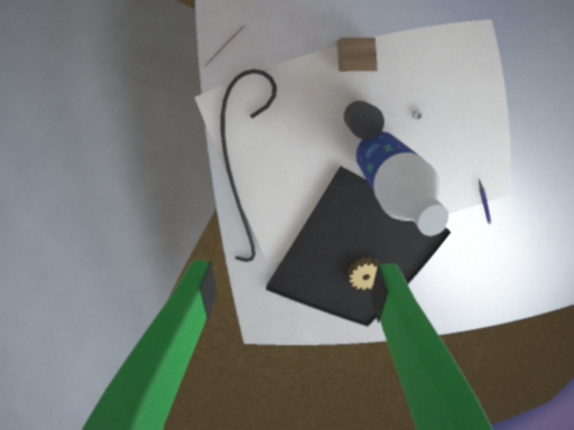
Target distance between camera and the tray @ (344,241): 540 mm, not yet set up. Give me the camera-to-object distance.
It's about 484 mm away.
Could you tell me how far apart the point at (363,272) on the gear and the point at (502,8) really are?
approx 512 mm
